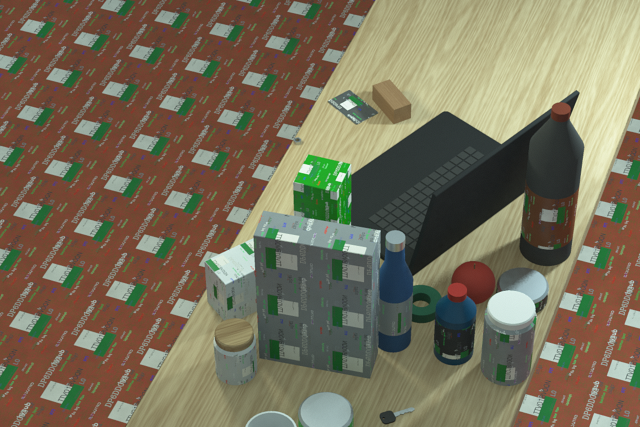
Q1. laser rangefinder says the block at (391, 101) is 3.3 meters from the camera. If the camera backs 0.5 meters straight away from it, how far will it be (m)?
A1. 3.8 meters.

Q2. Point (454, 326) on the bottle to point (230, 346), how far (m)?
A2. About 0.4 meters.

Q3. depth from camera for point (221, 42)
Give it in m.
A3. About 4.5 meters.

